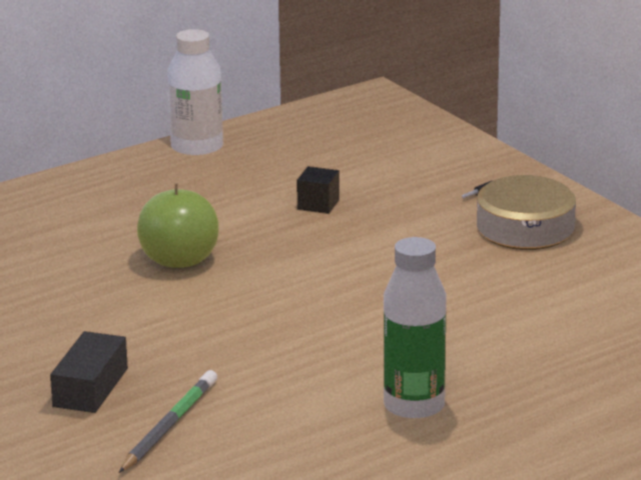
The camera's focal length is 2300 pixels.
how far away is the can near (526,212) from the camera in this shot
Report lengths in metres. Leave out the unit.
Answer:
1.95
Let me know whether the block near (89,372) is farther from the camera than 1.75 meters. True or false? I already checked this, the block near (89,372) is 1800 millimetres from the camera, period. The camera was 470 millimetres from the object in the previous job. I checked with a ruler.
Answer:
true
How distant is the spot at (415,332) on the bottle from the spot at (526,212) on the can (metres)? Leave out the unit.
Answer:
0.31
